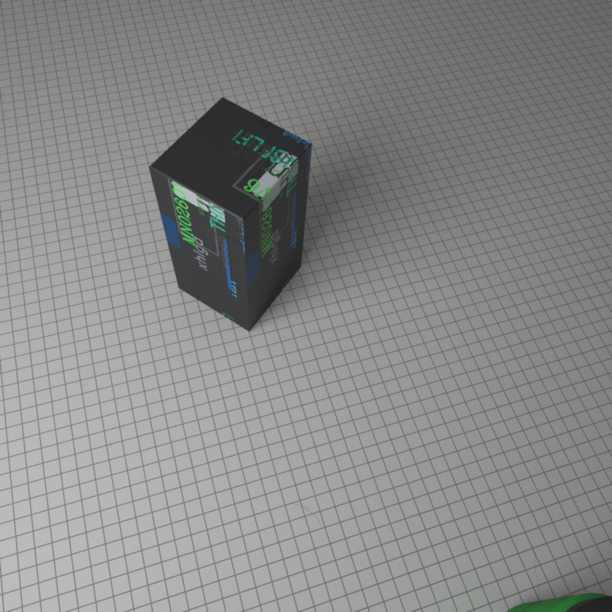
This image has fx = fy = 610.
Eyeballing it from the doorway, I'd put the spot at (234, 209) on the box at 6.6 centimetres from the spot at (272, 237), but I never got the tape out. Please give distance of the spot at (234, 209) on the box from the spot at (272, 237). 5.5 centimetres
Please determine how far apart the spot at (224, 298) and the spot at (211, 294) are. 1.3 centimetres
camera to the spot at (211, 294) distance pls 43.3 centimetres
